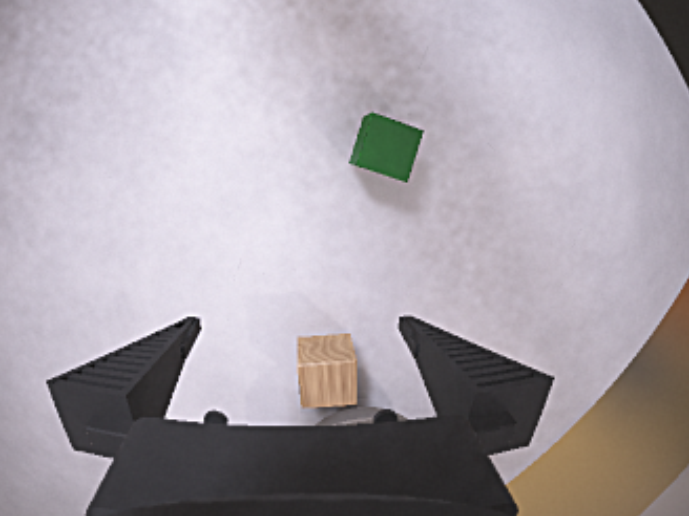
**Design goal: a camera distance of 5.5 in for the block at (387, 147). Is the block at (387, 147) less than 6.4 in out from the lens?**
no

